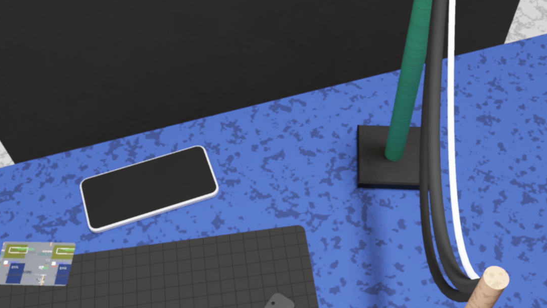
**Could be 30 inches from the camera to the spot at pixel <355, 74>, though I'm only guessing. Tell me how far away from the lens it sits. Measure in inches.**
51.4 inches

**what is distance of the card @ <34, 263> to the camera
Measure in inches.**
30.6 inches

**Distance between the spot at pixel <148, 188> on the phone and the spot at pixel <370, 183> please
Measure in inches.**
10.6 inches

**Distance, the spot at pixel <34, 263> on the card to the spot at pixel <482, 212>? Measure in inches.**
20.8 inches

